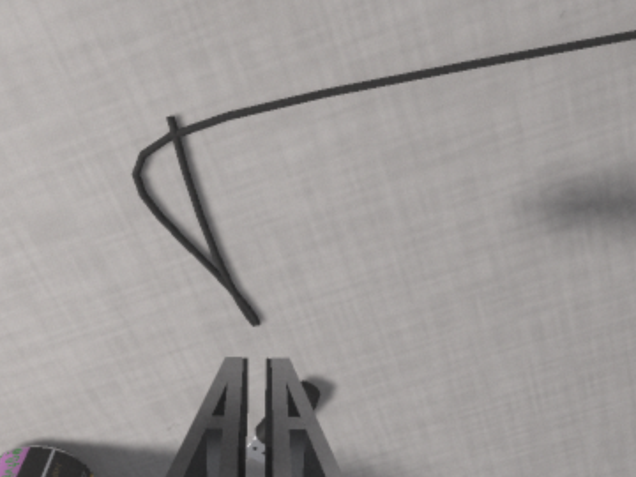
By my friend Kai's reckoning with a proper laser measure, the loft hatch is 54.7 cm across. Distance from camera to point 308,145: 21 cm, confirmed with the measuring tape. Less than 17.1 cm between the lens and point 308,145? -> no
